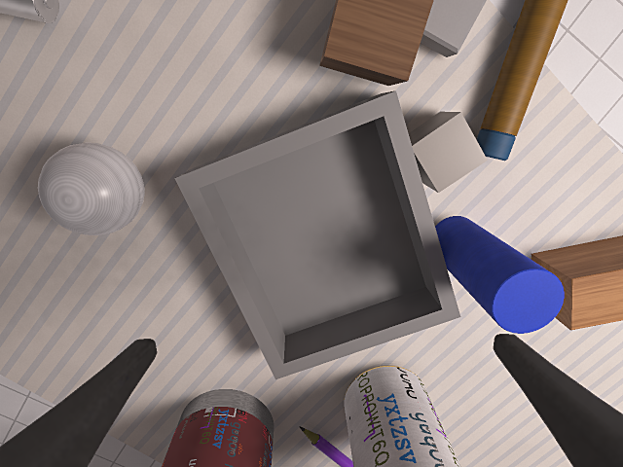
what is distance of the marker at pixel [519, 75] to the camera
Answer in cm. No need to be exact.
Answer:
around 17 centimeters
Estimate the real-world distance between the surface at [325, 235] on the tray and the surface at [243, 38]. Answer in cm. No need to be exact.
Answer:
around 11 centimeters
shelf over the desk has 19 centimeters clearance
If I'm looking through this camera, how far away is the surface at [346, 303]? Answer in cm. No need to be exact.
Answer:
around 22 centimeters
